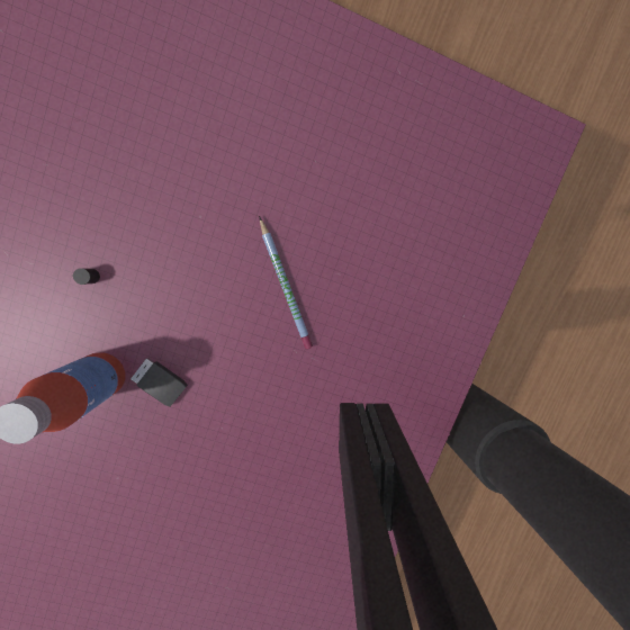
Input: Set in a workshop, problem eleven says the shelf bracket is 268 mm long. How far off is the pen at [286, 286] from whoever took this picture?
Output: The pen at [286, 286] sits about 321 mm away.
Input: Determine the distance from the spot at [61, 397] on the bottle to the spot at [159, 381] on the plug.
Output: Just about 87 mm.
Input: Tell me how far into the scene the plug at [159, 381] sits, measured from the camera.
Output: Looks like 326 mm.
